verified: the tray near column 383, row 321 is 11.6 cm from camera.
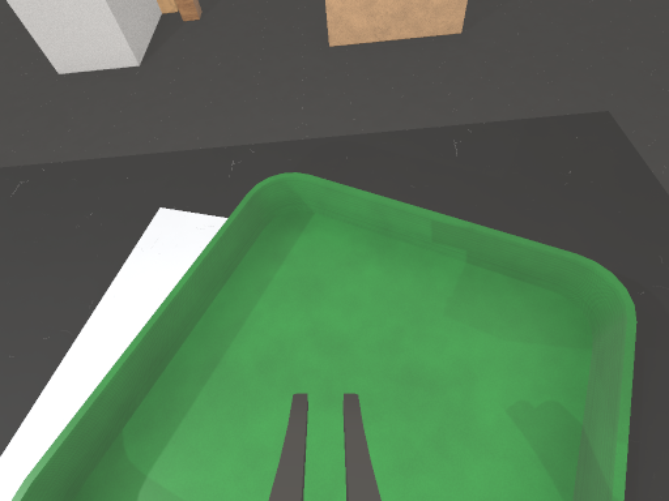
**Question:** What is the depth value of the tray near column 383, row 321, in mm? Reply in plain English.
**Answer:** From what you told me, 116mm.

